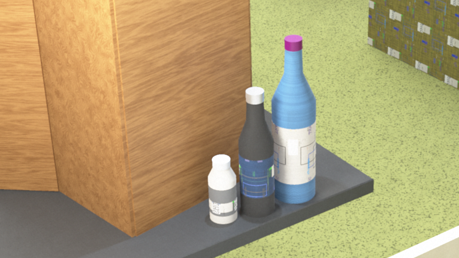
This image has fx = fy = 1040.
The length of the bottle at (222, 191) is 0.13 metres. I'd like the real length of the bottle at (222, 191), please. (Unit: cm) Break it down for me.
Actual size ≈ 13.0 cm (your figure)
So the length is 13.0 cm.
